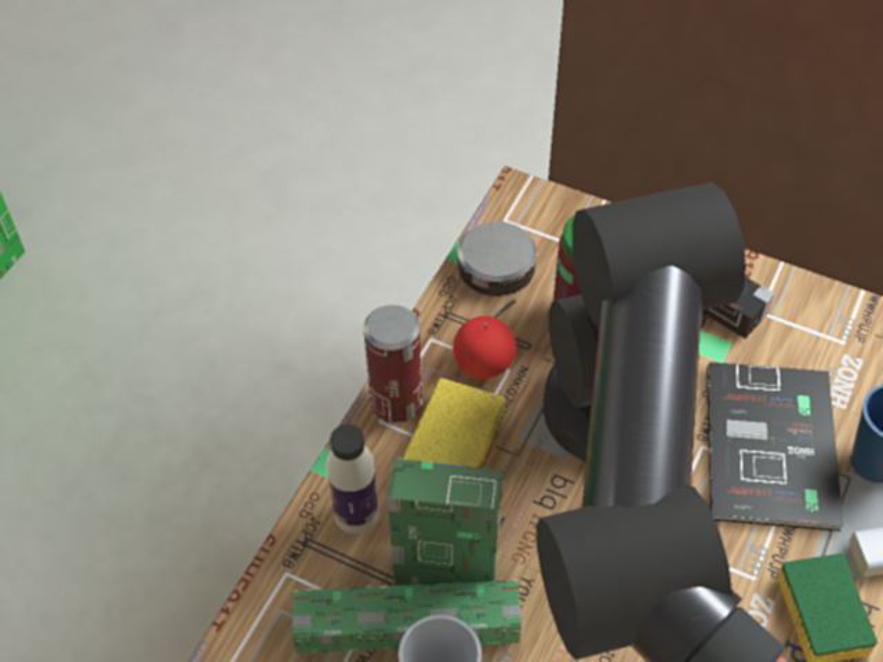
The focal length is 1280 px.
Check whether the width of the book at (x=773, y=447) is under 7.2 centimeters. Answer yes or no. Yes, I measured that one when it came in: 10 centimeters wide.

no

